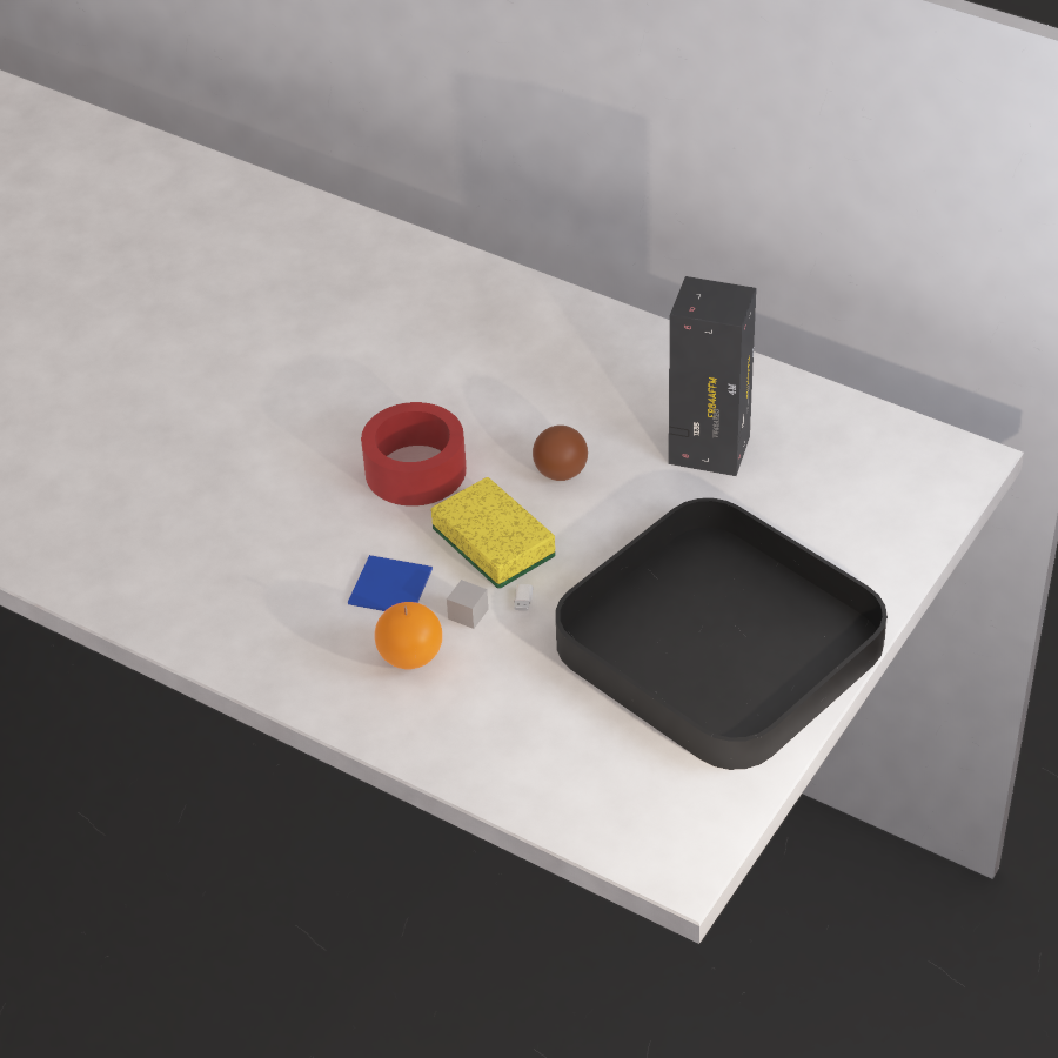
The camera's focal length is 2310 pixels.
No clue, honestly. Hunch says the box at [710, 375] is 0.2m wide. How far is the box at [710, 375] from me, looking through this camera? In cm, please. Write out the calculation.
Real span ~ 8.1 cm
Opposite edges: (669, 374), (751, 377)
Span in pixels = sqrt((751 - 669)**2 + (377 - 374)**2) = 82 px
Depth = focal length * real span / span in pixels = 2310 * 8.1 / 82 = 228.2 cm
